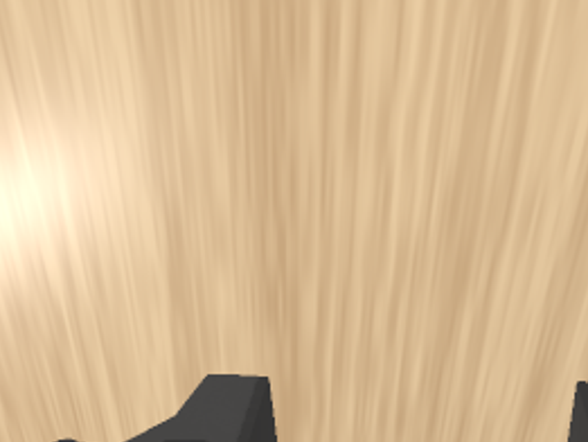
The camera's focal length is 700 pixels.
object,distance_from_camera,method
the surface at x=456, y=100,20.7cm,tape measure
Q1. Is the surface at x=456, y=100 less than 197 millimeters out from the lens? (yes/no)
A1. No.

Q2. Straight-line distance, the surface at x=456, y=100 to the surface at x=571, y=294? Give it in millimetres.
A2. 79

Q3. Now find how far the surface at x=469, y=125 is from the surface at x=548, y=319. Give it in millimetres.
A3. 78

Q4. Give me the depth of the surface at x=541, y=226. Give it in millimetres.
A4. 219

